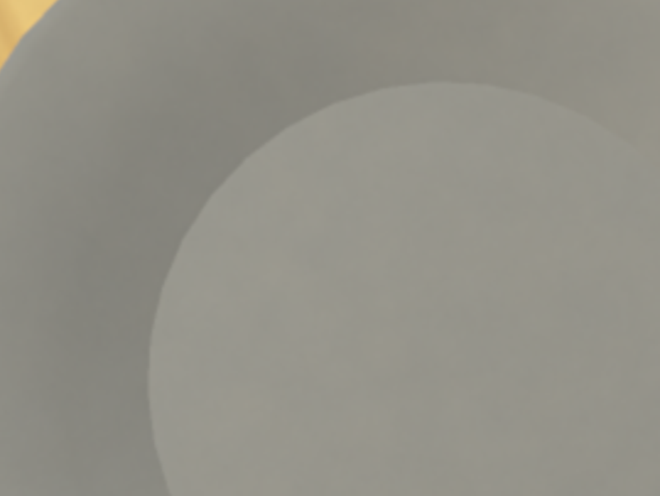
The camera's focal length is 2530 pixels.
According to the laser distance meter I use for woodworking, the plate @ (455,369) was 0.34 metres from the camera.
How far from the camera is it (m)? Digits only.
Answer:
0.34
